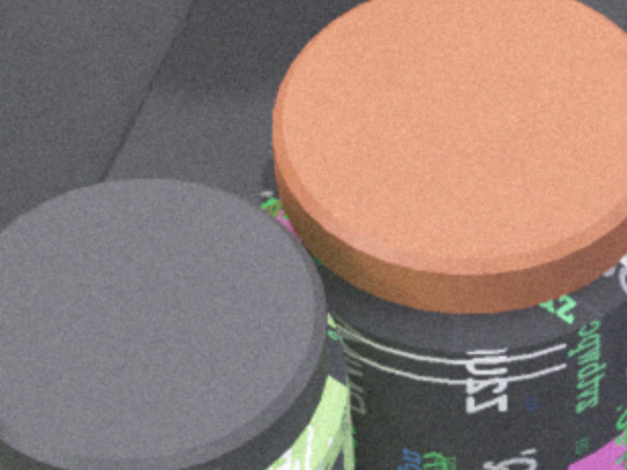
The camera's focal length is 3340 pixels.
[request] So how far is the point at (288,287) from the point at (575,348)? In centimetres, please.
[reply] about 5.8cm
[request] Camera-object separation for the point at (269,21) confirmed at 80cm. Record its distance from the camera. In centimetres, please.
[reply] 80cm
